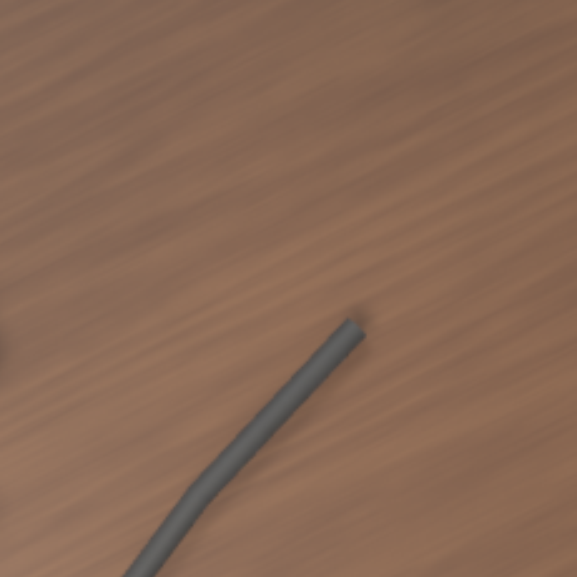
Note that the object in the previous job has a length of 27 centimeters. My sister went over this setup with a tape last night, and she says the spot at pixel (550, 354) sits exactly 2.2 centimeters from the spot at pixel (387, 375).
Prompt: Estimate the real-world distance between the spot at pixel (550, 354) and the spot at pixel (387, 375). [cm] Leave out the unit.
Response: 2.2

